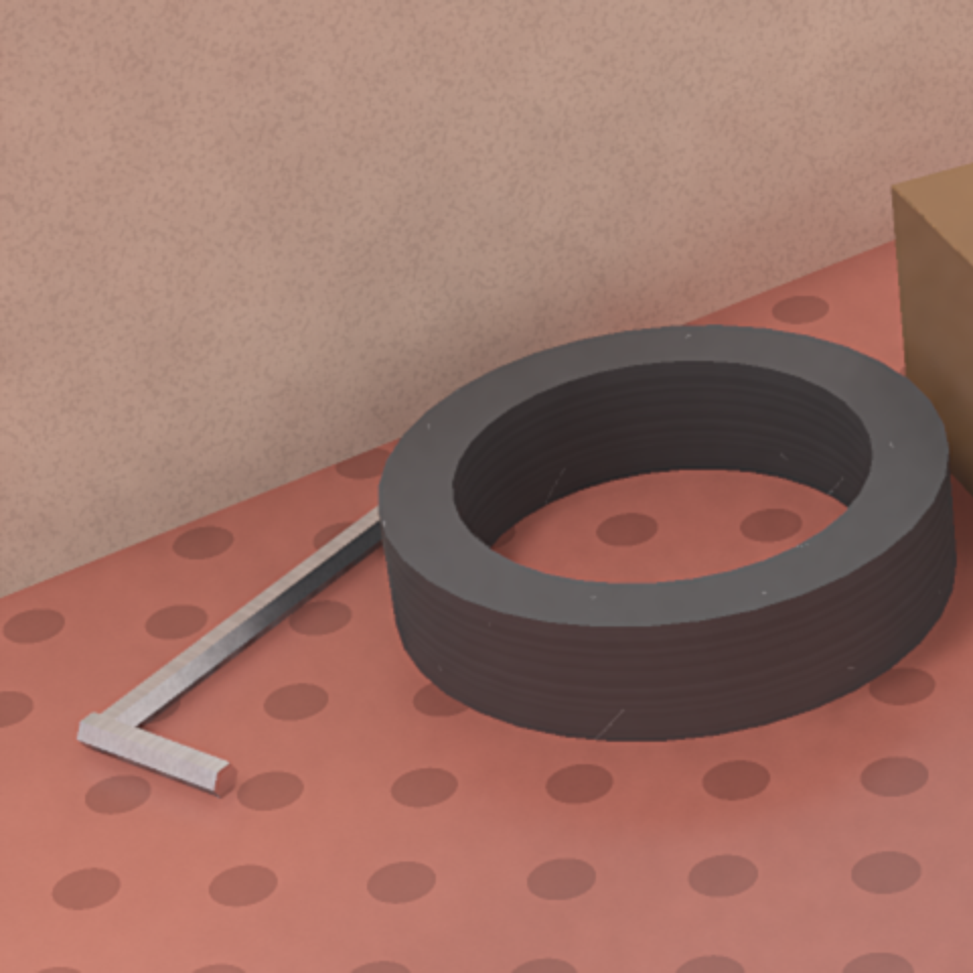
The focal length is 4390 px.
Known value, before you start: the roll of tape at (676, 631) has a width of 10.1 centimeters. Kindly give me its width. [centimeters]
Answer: 10.1
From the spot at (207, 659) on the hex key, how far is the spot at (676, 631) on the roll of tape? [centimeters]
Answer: 9.3
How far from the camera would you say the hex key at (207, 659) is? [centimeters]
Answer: 79
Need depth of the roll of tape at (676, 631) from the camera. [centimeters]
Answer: 75
